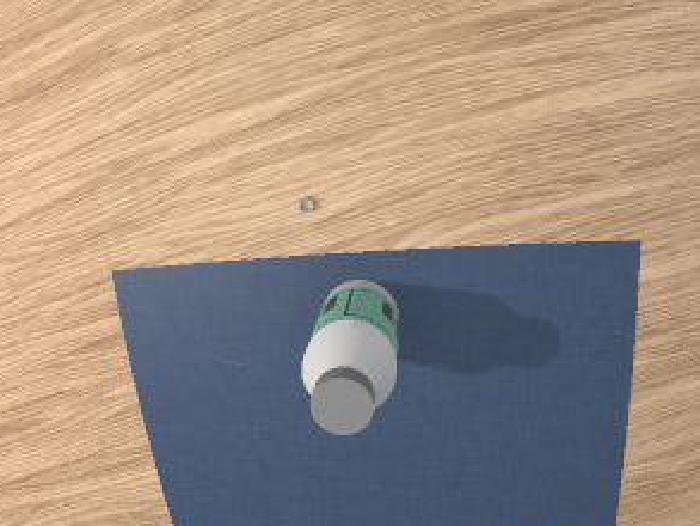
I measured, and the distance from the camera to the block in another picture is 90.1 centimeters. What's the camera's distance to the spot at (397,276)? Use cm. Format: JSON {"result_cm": 40.5}
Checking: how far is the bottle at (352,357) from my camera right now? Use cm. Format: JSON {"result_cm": 30.6}
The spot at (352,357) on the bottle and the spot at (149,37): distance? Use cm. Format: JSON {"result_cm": 24.4}
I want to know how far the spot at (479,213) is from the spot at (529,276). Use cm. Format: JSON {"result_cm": 5.3}
